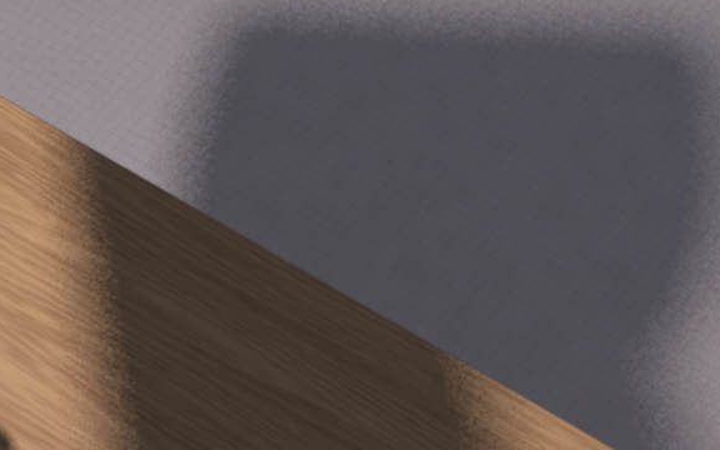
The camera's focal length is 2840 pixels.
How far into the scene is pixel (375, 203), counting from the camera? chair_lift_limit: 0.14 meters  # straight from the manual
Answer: 2.35 meters
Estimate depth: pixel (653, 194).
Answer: 2.37 meters
